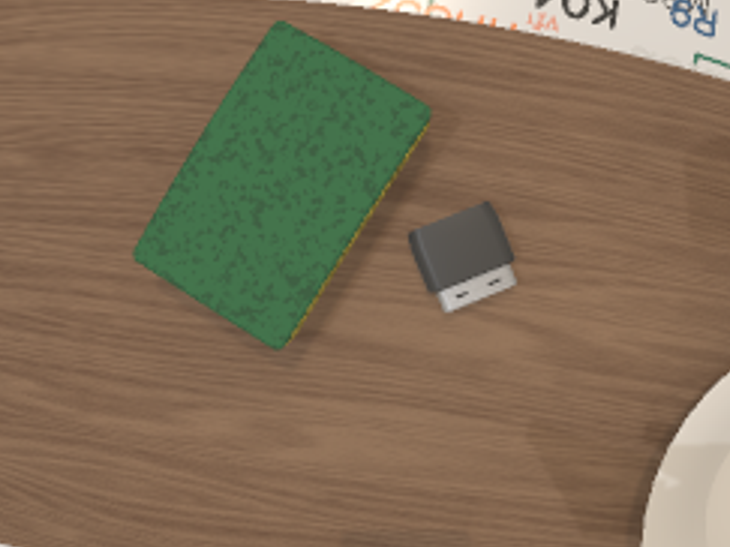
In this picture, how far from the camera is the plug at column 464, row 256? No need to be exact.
~23 cm
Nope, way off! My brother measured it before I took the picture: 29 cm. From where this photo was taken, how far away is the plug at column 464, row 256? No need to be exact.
29 cm
